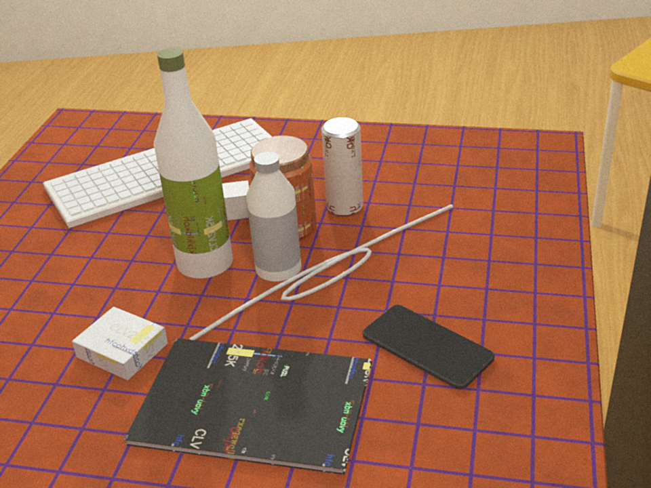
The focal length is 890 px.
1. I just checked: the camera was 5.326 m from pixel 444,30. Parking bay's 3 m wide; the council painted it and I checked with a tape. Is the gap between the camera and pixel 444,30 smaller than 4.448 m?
No.
